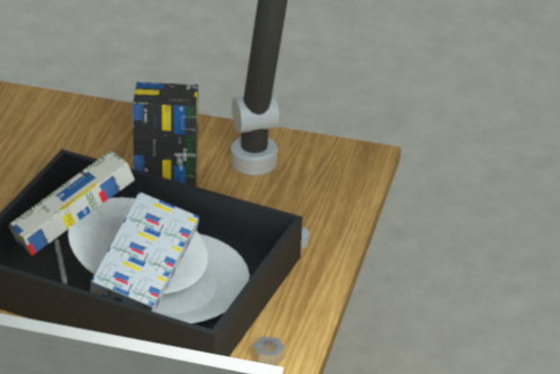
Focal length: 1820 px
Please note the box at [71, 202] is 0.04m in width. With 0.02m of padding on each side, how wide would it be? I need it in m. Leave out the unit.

0.08

